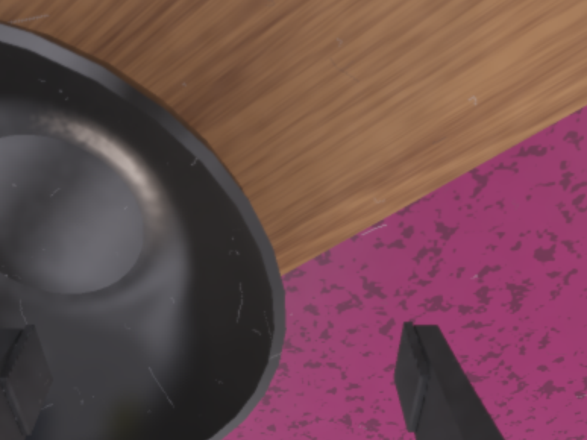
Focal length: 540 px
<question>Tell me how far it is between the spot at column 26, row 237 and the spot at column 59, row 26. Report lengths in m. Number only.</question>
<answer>0.07</answer>
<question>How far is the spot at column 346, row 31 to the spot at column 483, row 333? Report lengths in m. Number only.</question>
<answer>0.13</answer>
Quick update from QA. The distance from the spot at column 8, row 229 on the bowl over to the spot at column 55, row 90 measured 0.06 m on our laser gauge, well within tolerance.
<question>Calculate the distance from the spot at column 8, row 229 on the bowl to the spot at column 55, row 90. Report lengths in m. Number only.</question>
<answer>0.06</answer>
